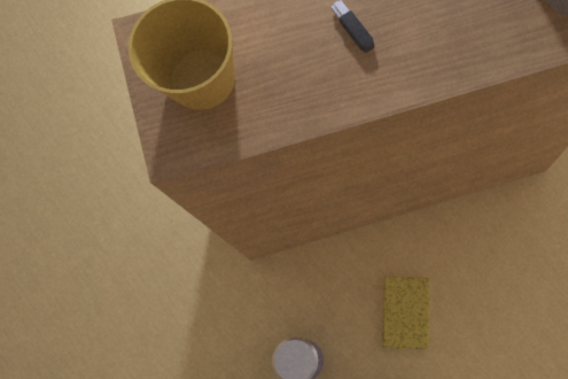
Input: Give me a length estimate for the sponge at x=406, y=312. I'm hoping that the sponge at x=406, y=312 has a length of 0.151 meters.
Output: 0.108 meters.
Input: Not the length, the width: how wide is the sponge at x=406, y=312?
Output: 0.07 meters.
